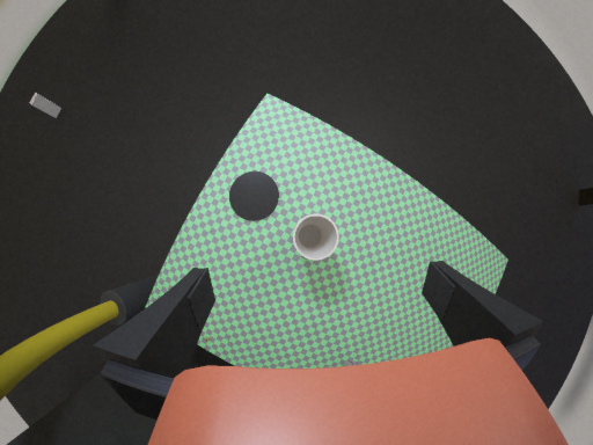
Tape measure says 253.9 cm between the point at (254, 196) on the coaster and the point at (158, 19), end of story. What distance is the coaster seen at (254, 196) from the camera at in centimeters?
63.6 cm
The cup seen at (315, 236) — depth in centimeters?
64 cm
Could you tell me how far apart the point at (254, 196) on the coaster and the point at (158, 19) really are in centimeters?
253.9 cm
